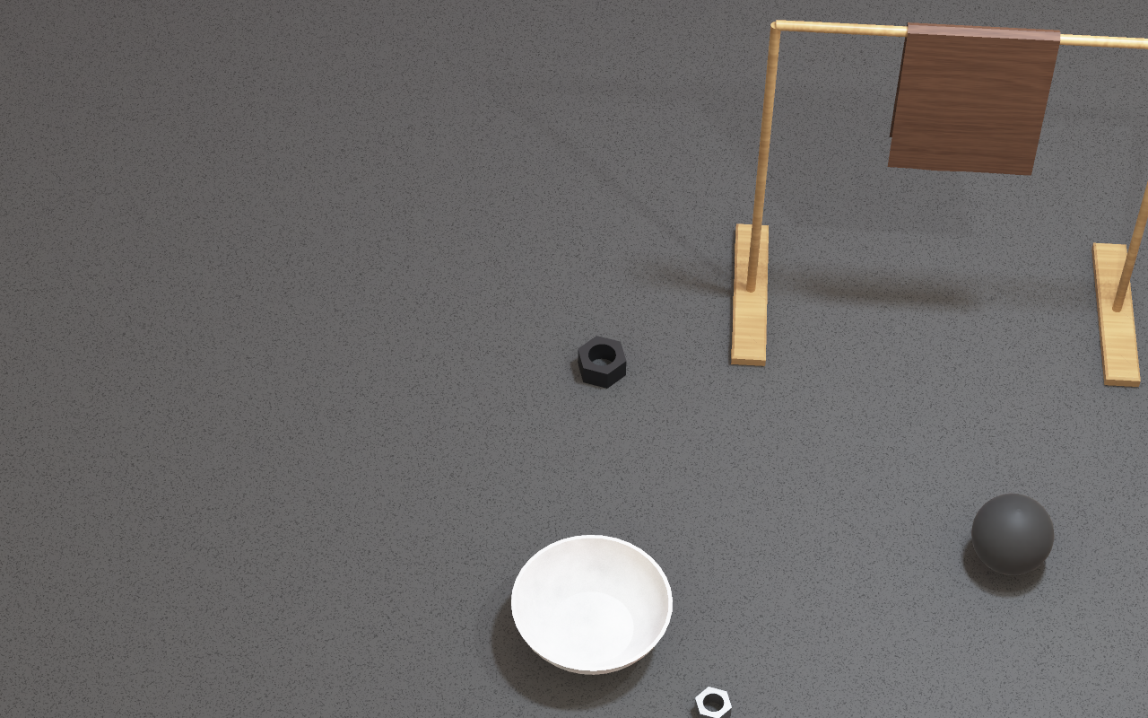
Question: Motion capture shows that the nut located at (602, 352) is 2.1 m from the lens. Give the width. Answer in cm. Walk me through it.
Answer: Depth ≈ 210.0 cm (given)
Endpoints: (578, 362), (625, 362)
Apparent size = 625 - 578 = 47 px
Focal length ≈ 2370 px
Real size = depth × apparent size / focal length = 210.0 × 47 / 2370 = 4.2 cm
